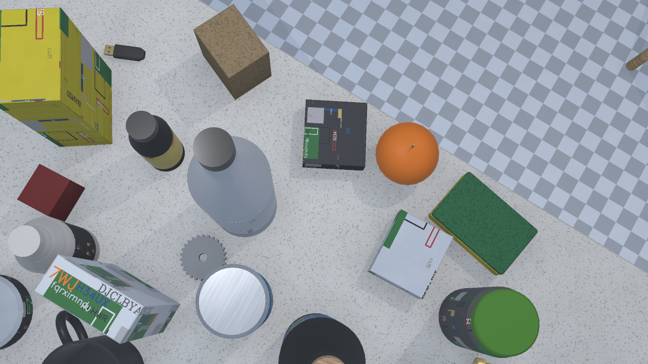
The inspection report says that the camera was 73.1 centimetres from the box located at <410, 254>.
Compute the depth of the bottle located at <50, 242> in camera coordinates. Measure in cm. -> About 62.5 centimetres
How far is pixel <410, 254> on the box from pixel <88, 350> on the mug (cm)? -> About 38.2 centimetres
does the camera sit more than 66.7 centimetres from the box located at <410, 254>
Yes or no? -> Yes
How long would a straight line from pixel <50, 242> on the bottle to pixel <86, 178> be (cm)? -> About 14.8 centimetres
